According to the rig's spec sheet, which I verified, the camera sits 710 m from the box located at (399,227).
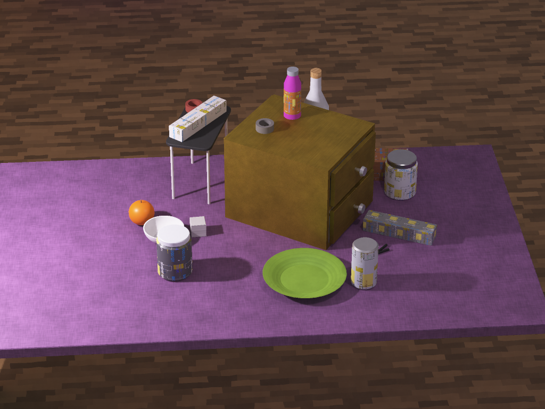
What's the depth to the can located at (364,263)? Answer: 4.03 m
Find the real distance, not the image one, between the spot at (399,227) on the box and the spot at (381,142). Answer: 2.02 m
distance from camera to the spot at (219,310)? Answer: 4.01 m
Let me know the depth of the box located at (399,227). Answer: I think there's been a mix-up: it looks like 4.24 m, not 710 m.
